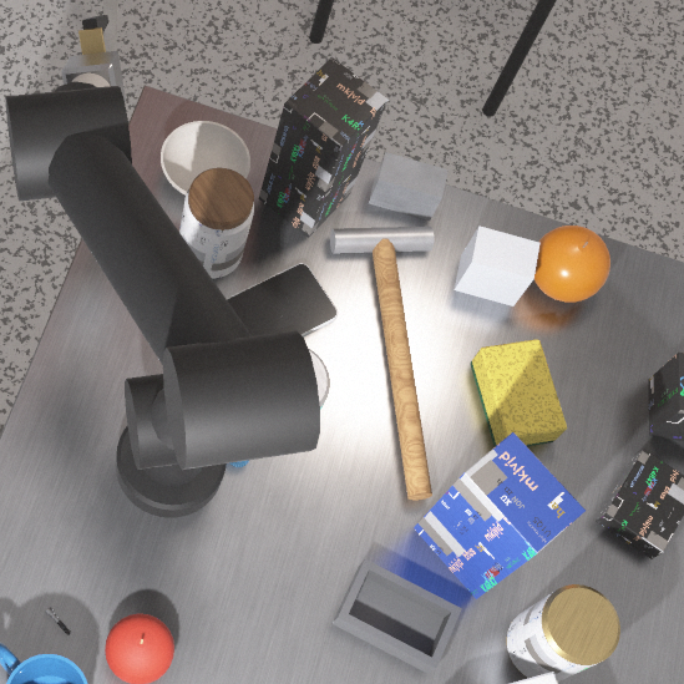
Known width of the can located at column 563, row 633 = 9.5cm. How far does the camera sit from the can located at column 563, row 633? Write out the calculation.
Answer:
Real size ≈ 9.5 cm, as given
Edge pixels: (544, 598), (581, 670)
Size in pixels = sqrt((581 - 544)^2 + (670 - 598)^2) = 81 px
Focal length ≈ 1290 px
Depth = focal length * real size / size in pixels = 1290 * 9.5 / 81 = 151.3 cm
